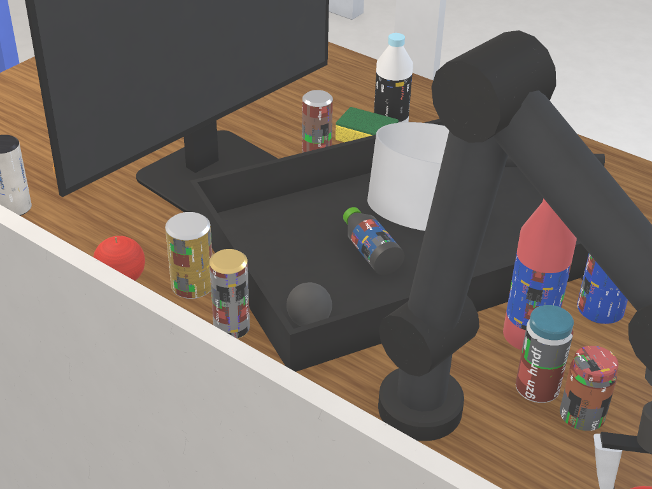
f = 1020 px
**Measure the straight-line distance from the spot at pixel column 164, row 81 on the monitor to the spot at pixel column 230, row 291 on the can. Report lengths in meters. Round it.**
0.4m

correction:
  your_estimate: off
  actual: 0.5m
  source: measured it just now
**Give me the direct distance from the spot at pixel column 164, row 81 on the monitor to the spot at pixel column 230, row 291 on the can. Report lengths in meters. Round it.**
0.5m

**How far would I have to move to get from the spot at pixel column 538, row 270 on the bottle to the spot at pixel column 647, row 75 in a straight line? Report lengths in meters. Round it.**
3.3m

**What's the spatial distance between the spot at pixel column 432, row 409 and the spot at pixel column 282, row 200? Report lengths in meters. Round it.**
0.7m

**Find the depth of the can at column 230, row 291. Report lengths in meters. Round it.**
1.8m

